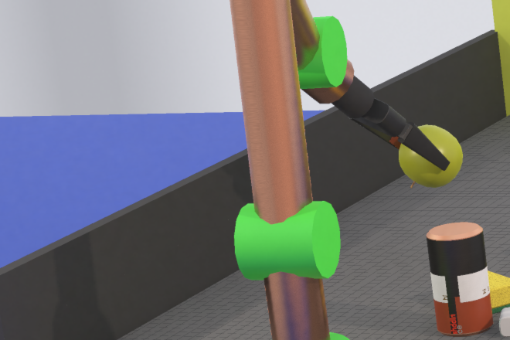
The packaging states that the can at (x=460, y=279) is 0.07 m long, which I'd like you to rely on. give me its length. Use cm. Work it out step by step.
Real span ≈ 7.0 cm, as given
Answer: 7.0 cm
